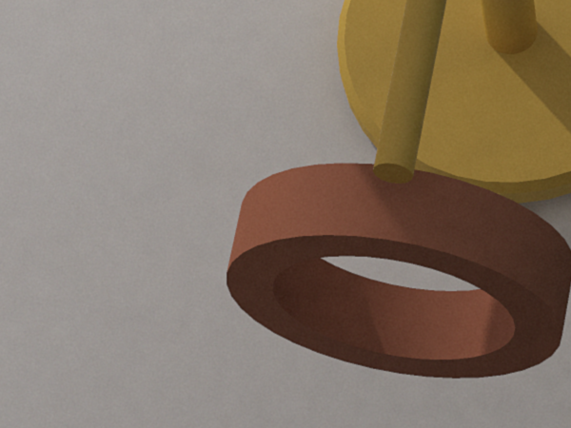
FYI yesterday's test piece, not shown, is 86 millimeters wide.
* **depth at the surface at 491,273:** 1114 millimeters
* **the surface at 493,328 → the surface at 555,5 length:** 199 millimeters
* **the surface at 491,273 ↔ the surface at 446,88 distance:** 223 millimeters
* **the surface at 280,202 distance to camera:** 1128 millimeters
